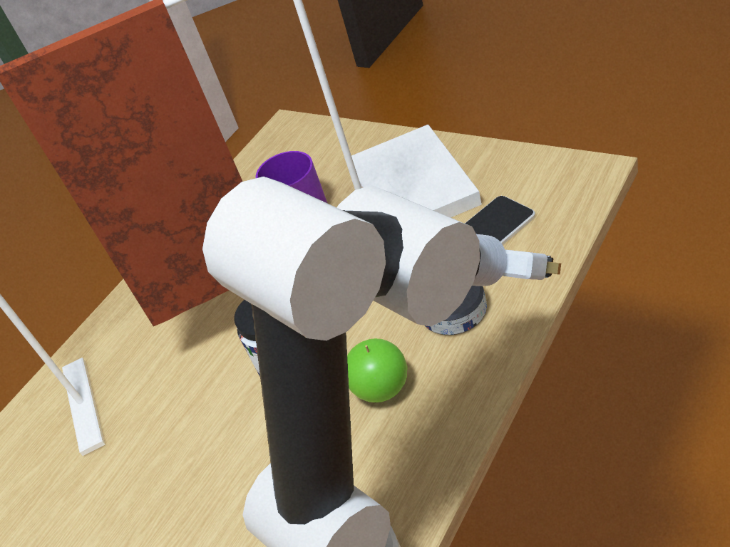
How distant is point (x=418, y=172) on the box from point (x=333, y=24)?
2357 millimeters
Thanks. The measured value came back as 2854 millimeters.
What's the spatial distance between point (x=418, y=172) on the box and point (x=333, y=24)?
2854 millimeters
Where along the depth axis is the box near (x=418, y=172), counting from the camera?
1499 millimeters
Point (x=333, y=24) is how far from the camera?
4145 millimeters
